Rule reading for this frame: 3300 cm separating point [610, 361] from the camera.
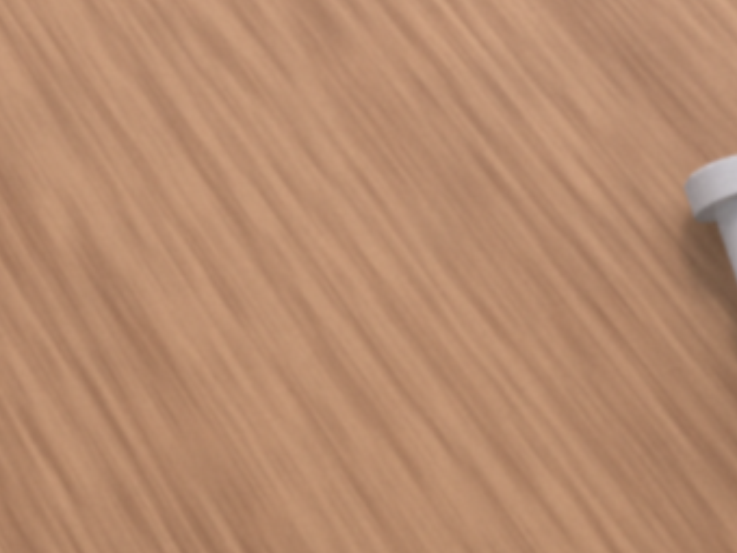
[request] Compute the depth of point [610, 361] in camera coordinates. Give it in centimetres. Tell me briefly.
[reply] 3300 cm can't be right. It looks like about 17.3 cm.
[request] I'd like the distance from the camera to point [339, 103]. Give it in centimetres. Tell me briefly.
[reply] It's about 19.4 cm away.
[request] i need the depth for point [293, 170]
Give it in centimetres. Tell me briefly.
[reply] Maybe 19.2 cm.
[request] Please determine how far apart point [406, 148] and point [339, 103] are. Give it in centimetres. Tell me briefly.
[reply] I'd say 1.4 cm.
